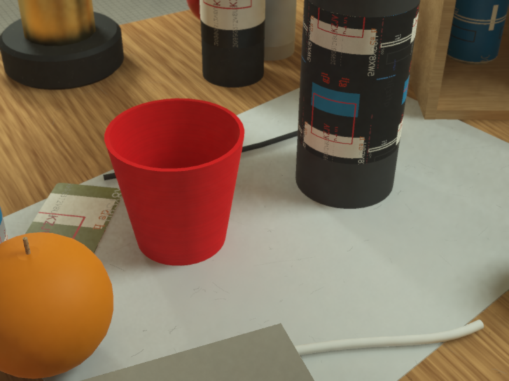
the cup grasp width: 78 millimeters
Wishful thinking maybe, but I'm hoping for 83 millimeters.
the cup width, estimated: 78 millimeters
